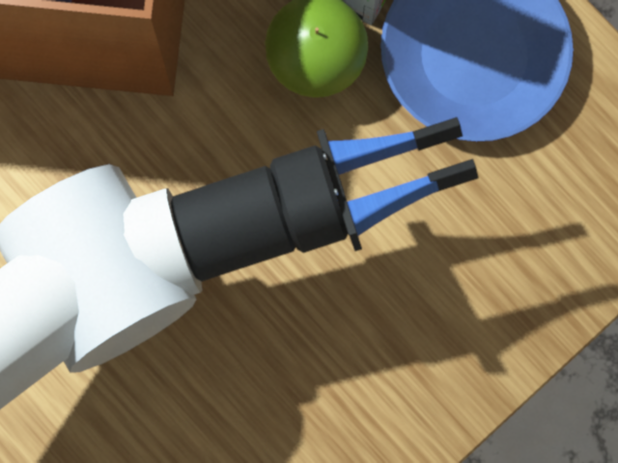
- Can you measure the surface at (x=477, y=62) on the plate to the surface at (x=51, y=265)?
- 0.41 meters
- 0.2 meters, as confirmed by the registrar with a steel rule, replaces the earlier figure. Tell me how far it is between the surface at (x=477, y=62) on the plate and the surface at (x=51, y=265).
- 0.2 meters
